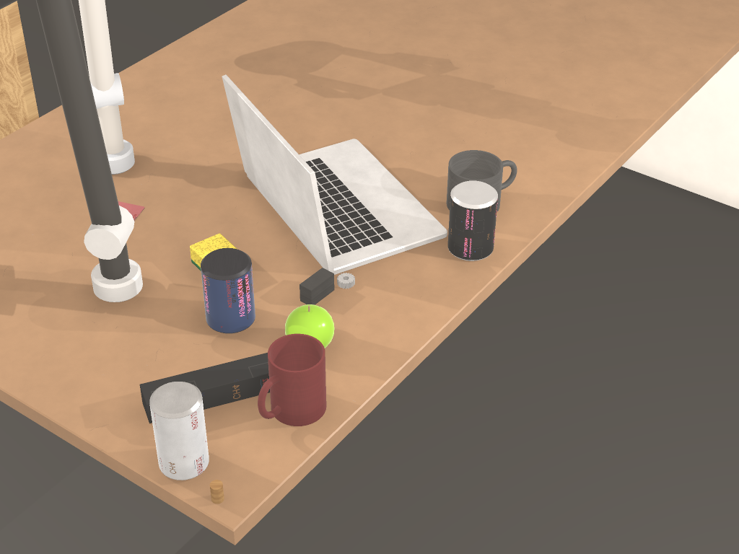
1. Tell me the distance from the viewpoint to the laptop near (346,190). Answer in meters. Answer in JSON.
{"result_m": 2.12}
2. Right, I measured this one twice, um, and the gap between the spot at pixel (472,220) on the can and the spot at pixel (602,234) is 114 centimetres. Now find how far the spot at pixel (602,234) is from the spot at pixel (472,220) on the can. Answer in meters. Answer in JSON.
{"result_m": 1.14}
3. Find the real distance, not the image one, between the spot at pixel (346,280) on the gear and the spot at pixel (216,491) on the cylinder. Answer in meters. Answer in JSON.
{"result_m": 0.43}
